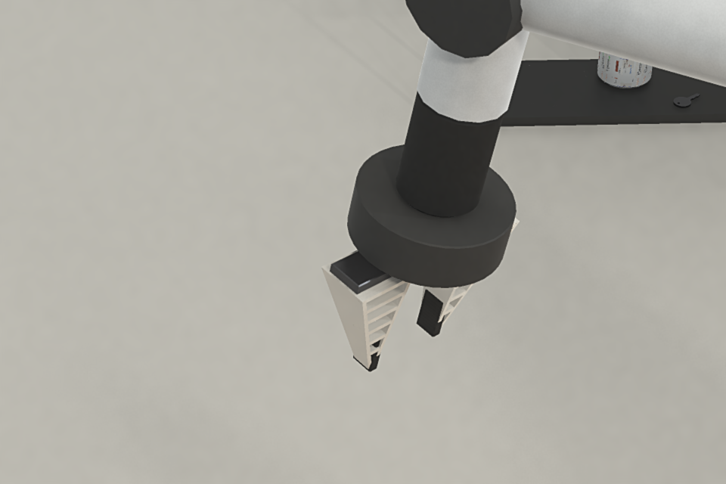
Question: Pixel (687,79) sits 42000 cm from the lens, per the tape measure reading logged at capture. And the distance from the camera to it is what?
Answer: Roughly 274.7 cm. The 42000 cm figure must have the wrong number or unit.

